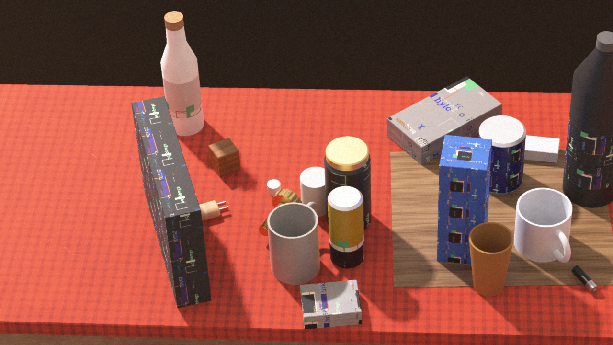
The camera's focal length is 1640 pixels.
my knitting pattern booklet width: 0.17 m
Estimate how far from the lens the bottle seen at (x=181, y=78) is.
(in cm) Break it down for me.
True size ~ 5.8 cm
Edge pixels: (162, 75), (197, 71)
Size in pixels = sqrt((197 - 162)**2 + (75 - 71)**2) = 35 px
Distance from the camera = focal length * true size / size in pixels = 1640 * 5.8 / 35 = 271.8 cm
